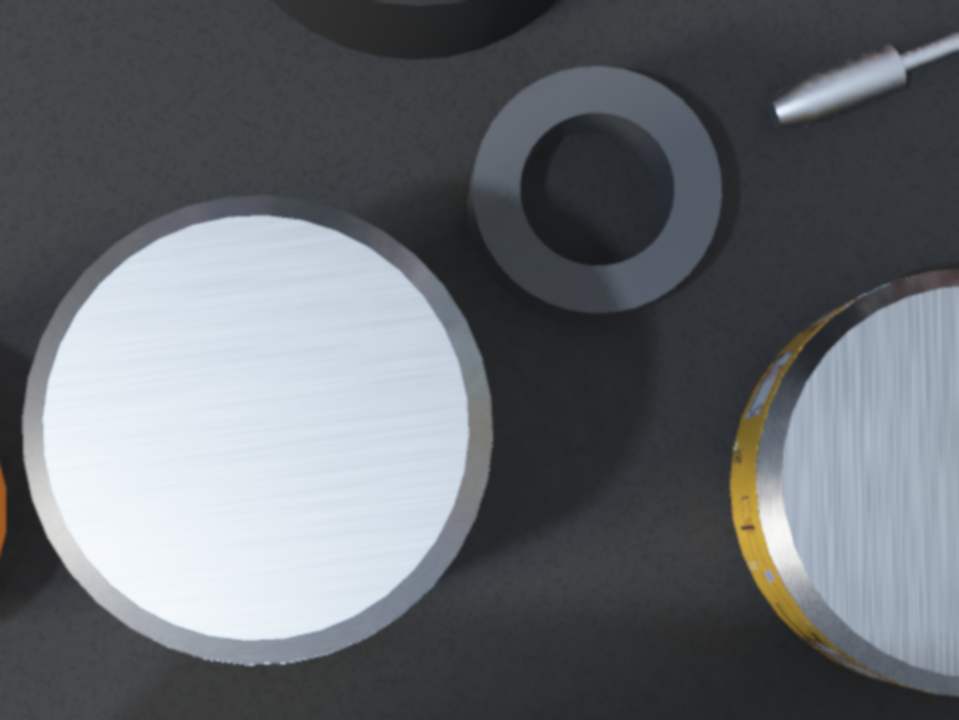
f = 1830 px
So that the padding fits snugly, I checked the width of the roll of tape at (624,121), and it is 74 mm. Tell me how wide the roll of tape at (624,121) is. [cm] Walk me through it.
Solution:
True size = 7.4 cm (given)
So the width is 7.4 cm.
